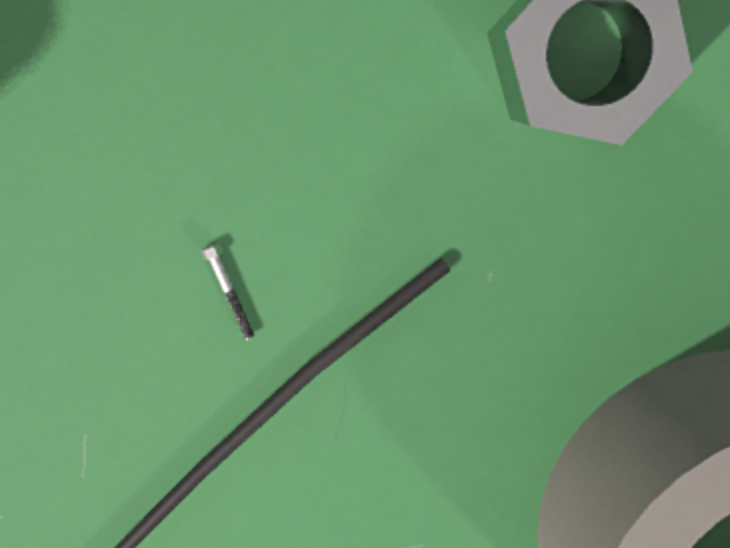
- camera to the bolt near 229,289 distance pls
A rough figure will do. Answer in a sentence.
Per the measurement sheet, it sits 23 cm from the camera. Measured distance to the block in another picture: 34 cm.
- It's 23 cm away.
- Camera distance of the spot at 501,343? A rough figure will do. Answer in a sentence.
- It's 24 cm away.
